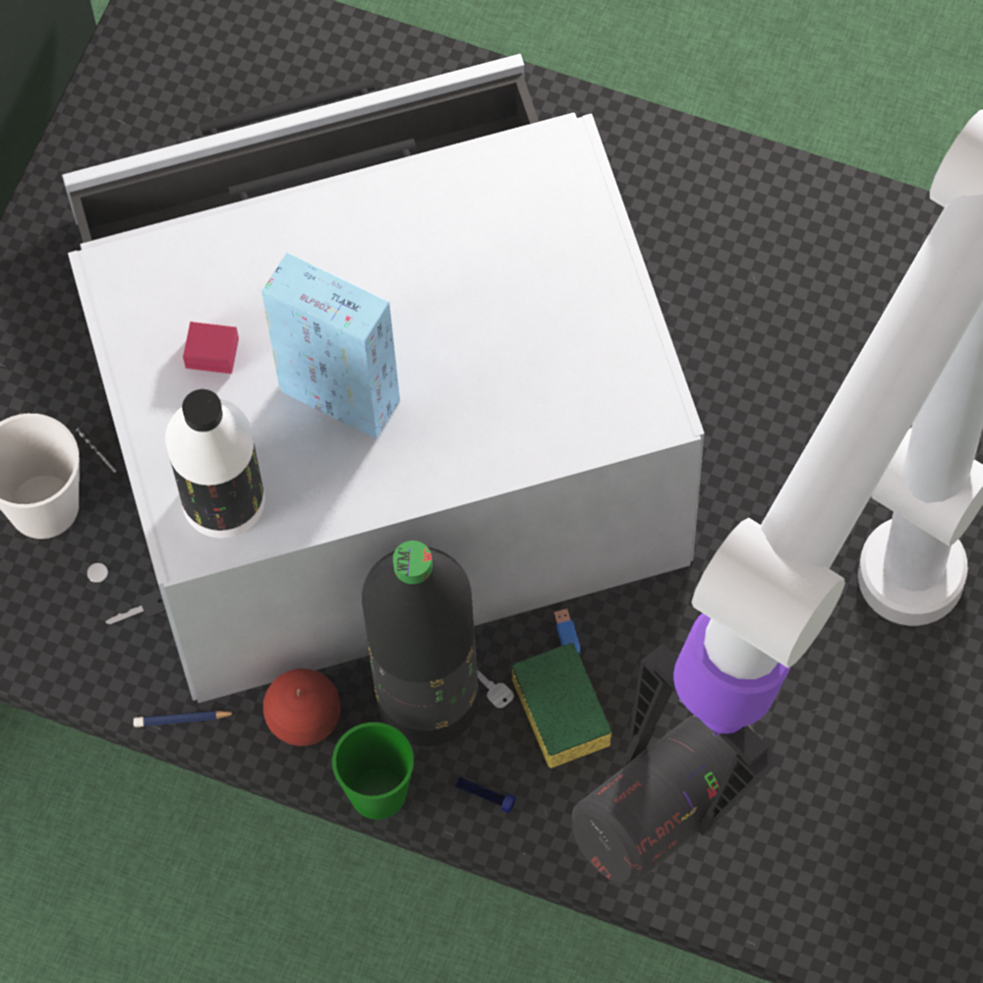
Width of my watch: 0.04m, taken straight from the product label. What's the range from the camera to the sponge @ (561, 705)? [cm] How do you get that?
Actual size: about 6.0 cm
Edge pixels: (529, 718), (593, 691)
Size in pixels = sqrt((593 - 529)^2 + (718 - 691)^2) = 69 px
Focal length: about 3330 px
Distance from the camera = focal length * actual size / size in pixels = 3330 * 6.0 / 69 = 289.6 cm
